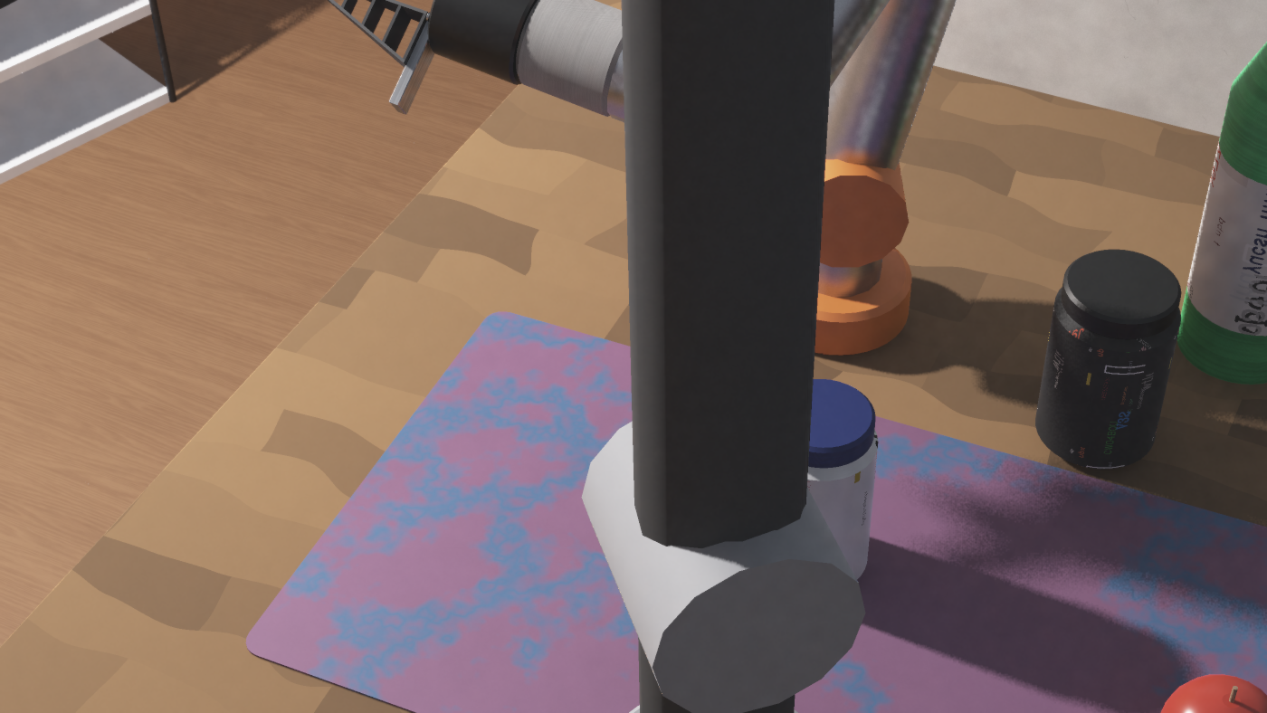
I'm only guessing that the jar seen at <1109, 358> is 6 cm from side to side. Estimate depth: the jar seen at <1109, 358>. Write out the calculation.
Real size ≈ 6.9 cm
Edges: (1047, 346), (1170, 371)
Apparent size = √((1170 − 1047)² + (371 − 346)²) = 126 px
Focal length ≈ 2010 px
Depth = focal length × real size / apparent size = 2010 × 6.9 / 126 = 110.1 cm
